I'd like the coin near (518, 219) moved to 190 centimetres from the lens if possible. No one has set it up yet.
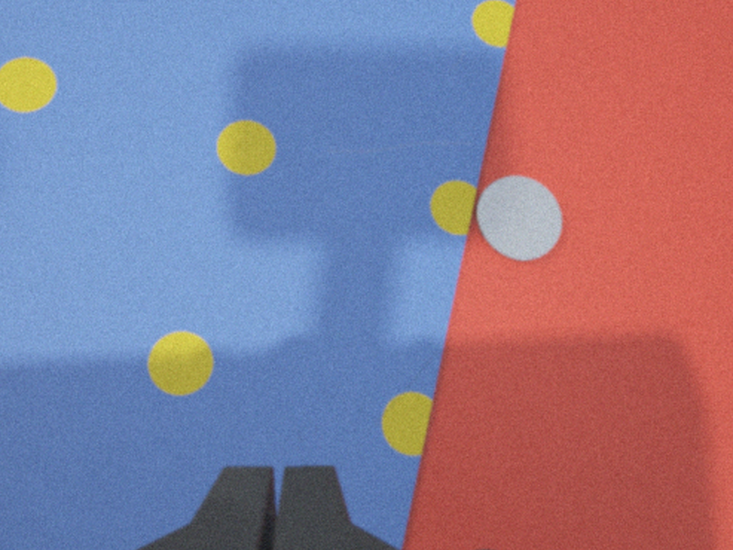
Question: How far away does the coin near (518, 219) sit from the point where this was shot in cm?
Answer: Estimated at 19 cm.

